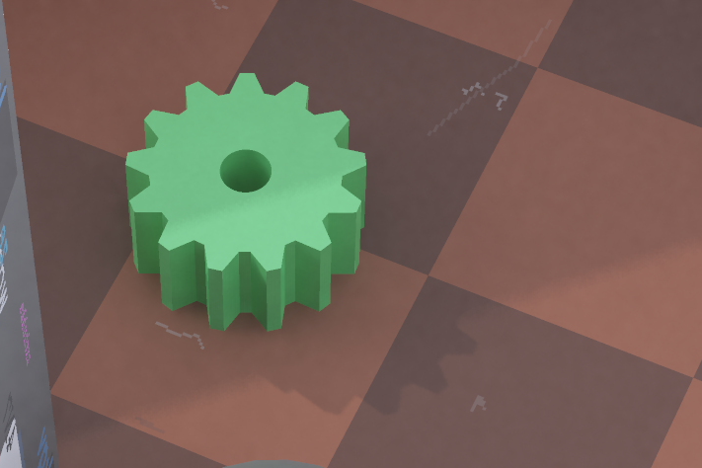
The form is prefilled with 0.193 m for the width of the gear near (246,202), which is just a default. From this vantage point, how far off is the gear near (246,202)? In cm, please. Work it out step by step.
Real size ≈ 3.0 cm
Edges: (128, 202), (364, 202)
Apparent size = 364 - 128 = 236 px
Focal length ≈ 3200 px
Depth = focal length × real size / apparent size = 3200 × 3.0 / 236 = 40.7 cm
